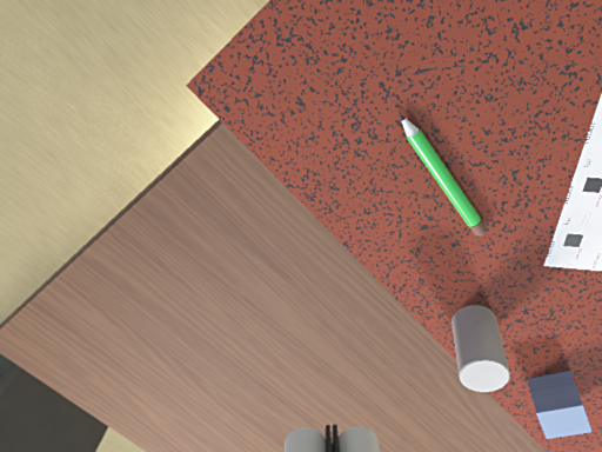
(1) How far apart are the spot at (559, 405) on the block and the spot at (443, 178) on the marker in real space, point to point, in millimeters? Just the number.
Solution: 249
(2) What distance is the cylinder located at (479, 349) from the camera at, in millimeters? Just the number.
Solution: 418
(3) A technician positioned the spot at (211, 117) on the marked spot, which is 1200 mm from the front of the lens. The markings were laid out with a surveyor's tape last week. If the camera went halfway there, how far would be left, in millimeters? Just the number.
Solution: 600
